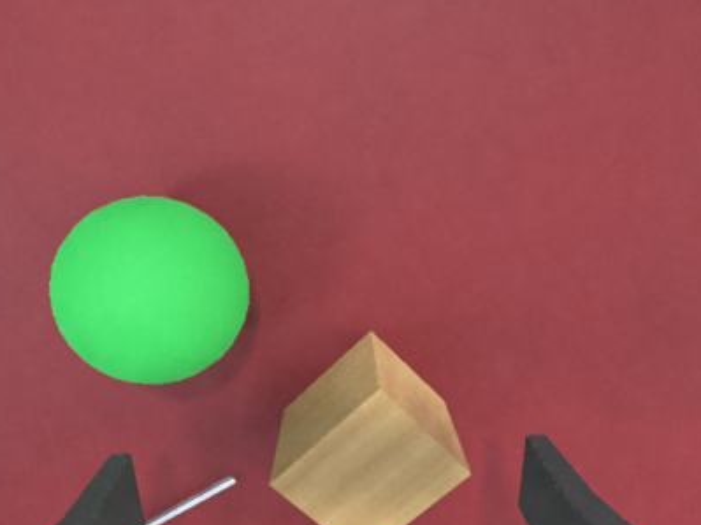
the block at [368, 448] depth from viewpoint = 4.7in
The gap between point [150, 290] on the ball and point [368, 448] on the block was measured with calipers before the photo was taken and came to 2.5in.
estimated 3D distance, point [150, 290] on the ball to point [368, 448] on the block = 2.5in
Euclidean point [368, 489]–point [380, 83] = 4.1in
